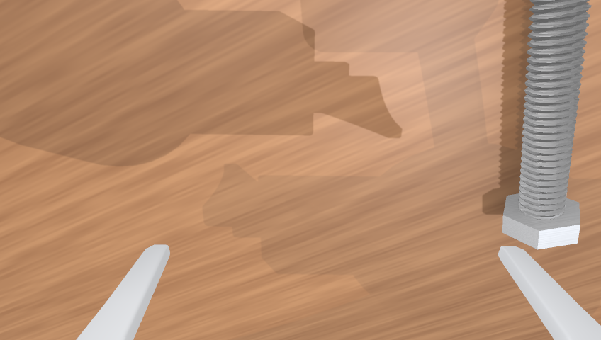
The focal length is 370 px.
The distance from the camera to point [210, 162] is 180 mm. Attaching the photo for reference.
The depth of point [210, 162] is 180 mm.
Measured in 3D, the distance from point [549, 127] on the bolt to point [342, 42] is 88 mm.
